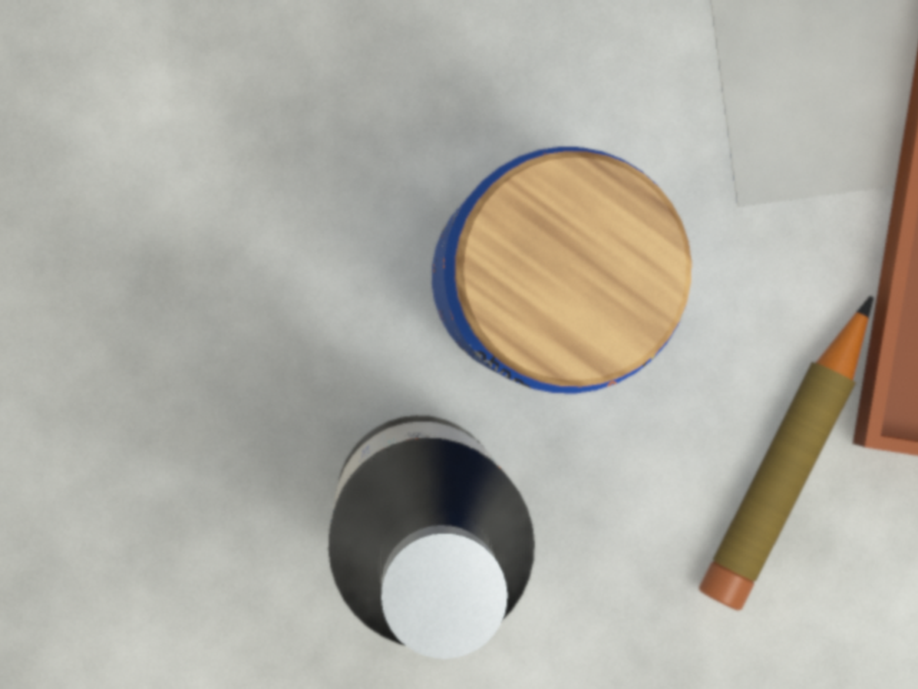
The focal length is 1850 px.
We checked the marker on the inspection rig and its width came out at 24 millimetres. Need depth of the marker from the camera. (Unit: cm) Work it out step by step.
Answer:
Real size = 2.4 cm (your figure)
Edges: (773, 438), (816, 460)
Apparent size = √((816 - 773)² + (460 - 438)²) = 48 px
Depth = focal length · real size / apparent size = 1850 · 2.4 / 48 = 92.5 cm
